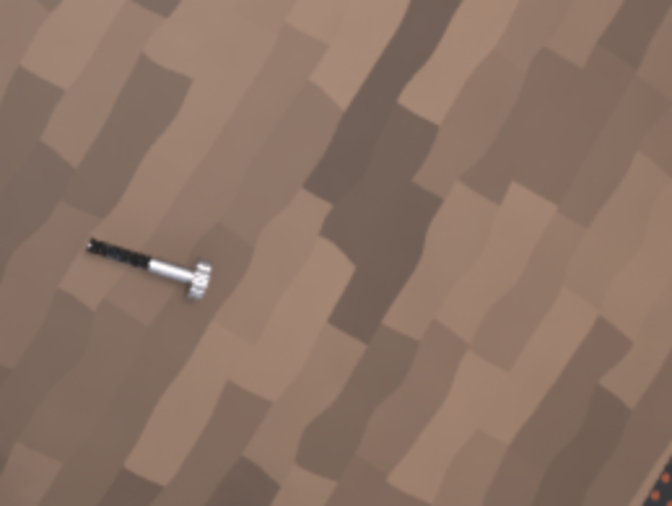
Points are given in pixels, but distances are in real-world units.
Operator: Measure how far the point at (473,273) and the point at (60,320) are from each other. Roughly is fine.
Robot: Somewhere around 13 cm.
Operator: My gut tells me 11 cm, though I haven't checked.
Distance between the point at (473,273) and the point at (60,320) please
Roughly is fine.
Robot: Just about 13 cm.
